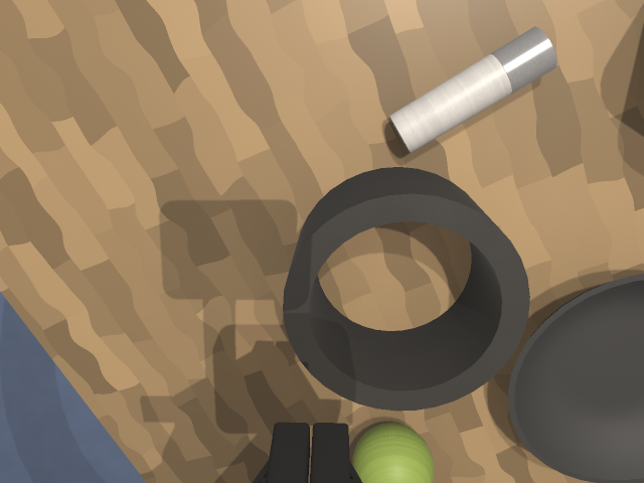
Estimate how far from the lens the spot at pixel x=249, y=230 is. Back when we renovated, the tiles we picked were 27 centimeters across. roughly 22.8 centimeters
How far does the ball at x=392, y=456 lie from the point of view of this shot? roughly 23 centimeters
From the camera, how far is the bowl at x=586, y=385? roughly 24.4 centimeters
